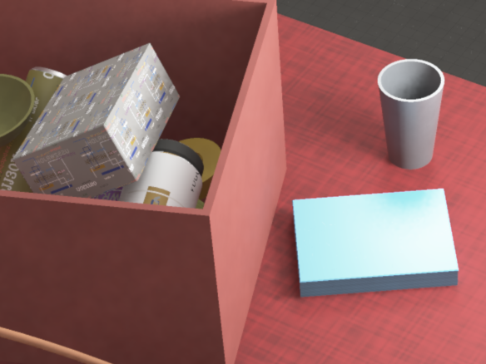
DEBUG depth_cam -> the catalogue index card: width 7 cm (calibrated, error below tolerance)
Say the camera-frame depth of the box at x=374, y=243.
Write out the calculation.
Physical size ≈ 15.3 cm
Edge pixels: (296, 248), (451, 236)
Size in pixels = √((451 - 296)² + (248 - 236)²) = 155 px
Focal length ≈ 1700 px
Distance = focal length · physical size / size in pixels = 1700 · 15.3 / 155 = 167.8 cm
